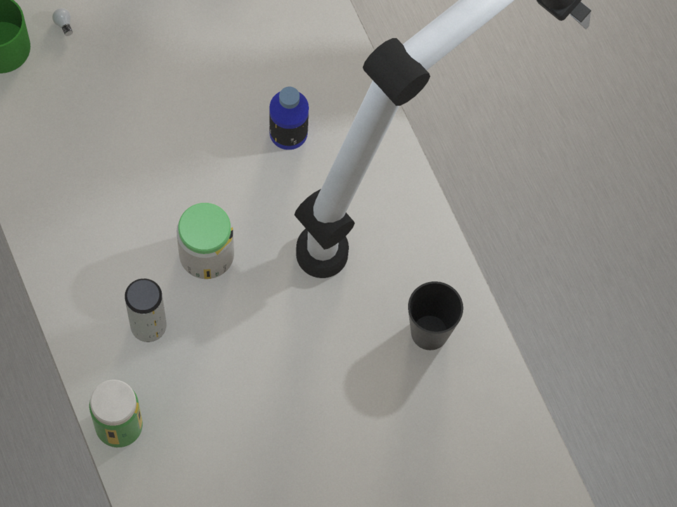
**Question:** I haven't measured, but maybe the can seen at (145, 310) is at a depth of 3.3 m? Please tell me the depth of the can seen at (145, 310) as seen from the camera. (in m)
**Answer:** around 2.79 m

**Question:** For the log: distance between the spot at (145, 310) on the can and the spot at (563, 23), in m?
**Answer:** around 1.65 m

